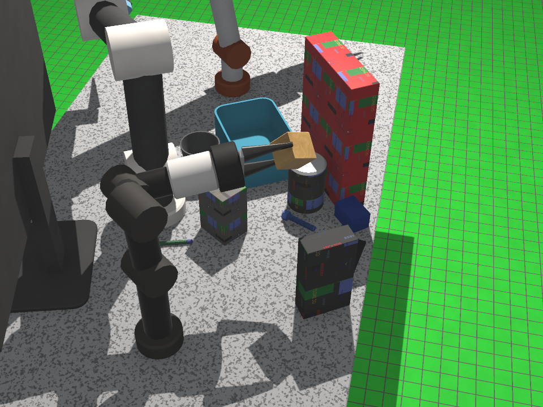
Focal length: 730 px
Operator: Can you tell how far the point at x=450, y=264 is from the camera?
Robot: 89.7 inches.
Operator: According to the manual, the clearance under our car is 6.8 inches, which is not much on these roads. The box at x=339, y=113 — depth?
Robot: 52.7 inches.
